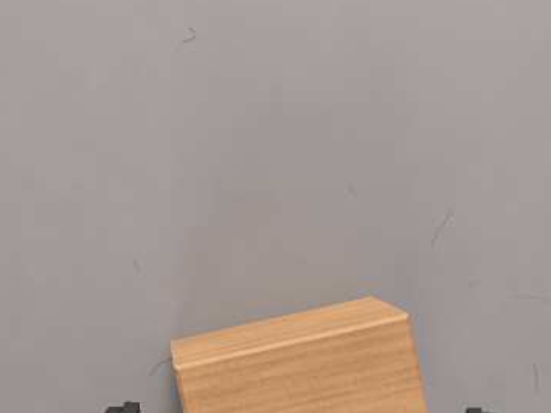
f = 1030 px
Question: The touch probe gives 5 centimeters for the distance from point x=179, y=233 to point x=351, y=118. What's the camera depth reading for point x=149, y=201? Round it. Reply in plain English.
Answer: Depth: 25 centimeters.

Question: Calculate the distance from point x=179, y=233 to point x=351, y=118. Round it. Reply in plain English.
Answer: 5 centimeters

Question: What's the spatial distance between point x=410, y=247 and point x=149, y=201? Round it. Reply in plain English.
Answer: 6 centimeters

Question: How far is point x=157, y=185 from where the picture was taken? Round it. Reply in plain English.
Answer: 25 centimeters.

